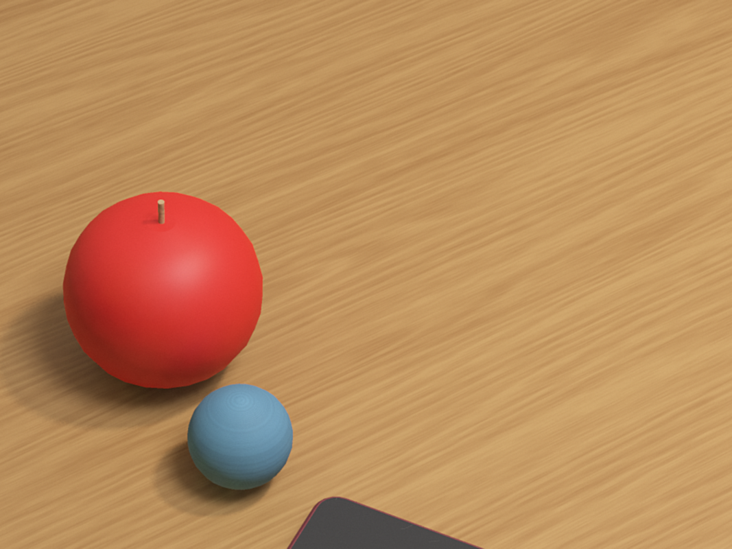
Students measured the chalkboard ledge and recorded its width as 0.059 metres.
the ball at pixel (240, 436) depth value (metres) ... 0.973
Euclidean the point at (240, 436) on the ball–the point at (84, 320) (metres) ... 0.08
